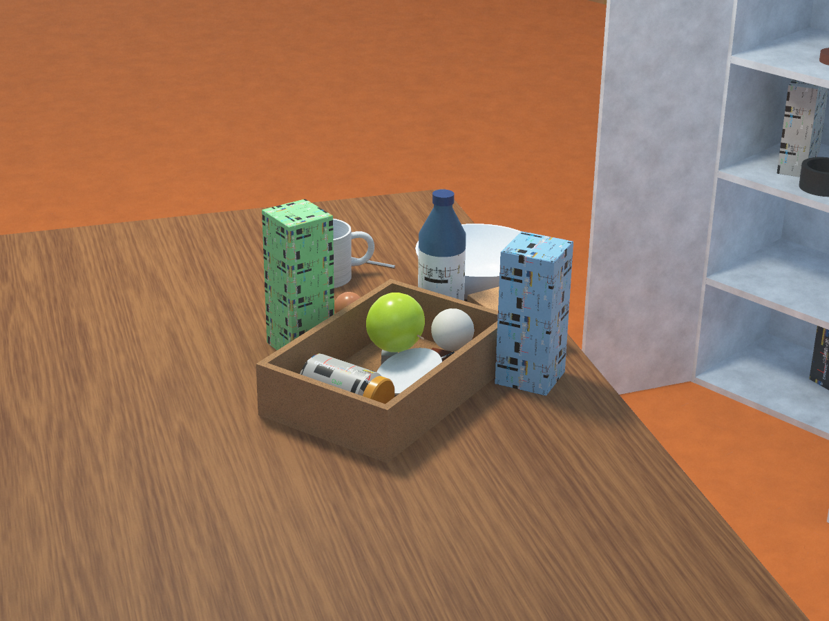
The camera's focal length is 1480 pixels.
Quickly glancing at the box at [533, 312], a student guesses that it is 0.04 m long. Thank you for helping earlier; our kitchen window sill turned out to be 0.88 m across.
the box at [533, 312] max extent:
0.21 m.
